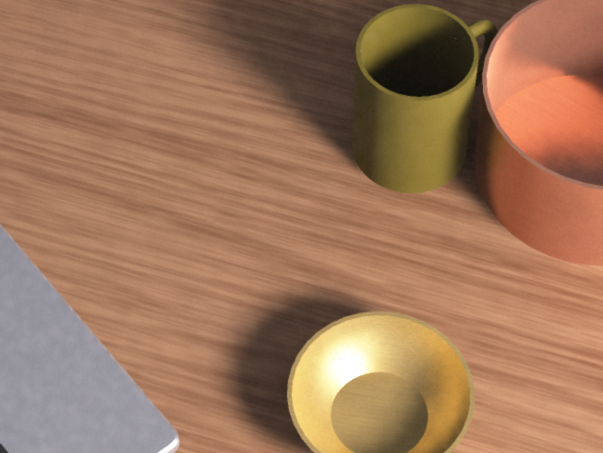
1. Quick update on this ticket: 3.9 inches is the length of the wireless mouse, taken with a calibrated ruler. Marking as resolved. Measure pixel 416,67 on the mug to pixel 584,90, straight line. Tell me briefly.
Roughly 5.2 inches in a straight line.
